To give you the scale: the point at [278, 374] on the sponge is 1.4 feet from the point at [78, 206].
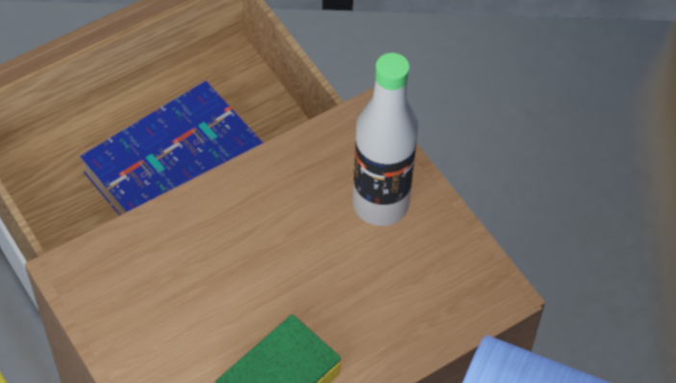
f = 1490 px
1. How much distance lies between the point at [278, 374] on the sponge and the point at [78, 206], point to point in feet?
The direct distance between the point at [278, 374] on the sponge and the point at [78, 206] works out to 1.4 feet.
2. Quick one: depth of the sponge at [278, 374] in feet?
Measured from the camera, the sponge at [278, 374] is 4.7 feet away.
